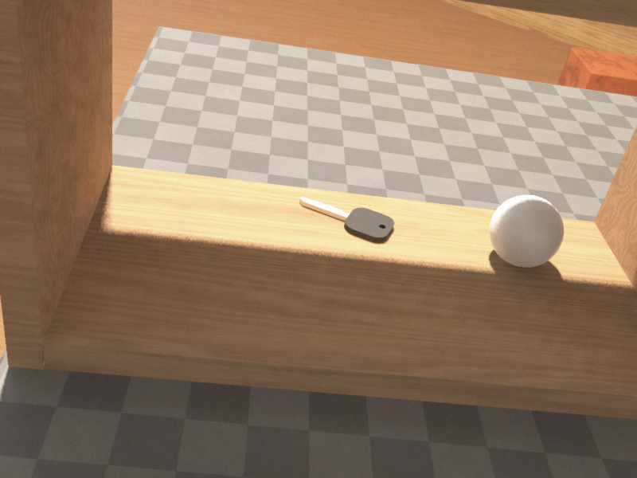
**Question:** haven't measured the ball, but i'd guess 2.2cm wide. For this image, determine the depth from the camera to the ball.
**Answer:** Roughly 39.9cm.

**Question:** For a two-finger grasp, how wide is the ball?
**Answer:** Roughly 3.9cm.

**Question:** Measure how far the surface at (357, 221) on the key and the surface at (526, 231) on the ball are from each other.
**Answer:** Roughly 9.5cm.

